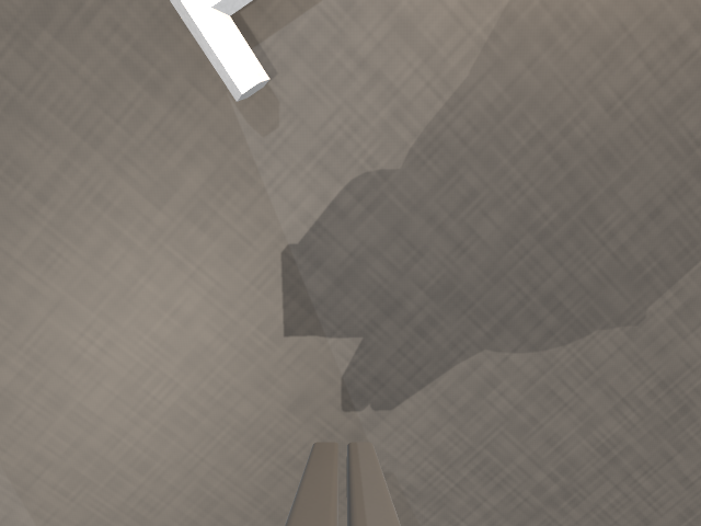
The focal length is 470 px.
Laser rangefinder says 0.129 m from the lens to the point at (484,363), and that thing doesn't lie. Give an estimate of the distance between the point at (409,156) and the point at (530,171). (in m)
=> The distance from the point at (409,156) to the point at (530,171) is 0.031 m.
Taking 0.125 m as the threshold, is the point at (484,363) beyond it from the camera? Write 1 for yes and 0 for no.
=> 1
